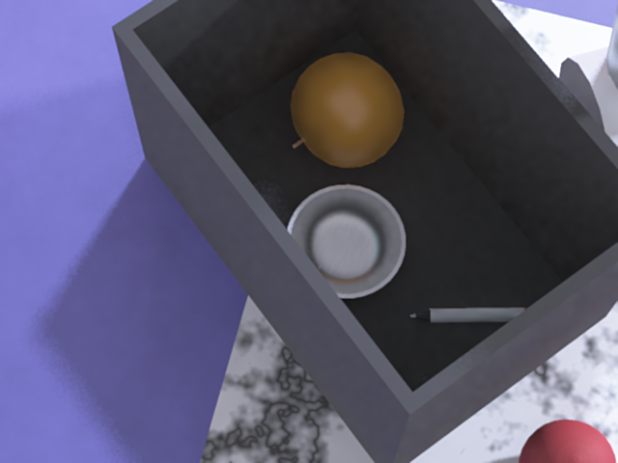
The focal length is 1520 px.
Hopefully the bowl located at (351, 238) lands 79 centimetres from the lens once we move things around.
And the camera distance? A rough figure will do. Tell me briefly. Around 111 centimetres.
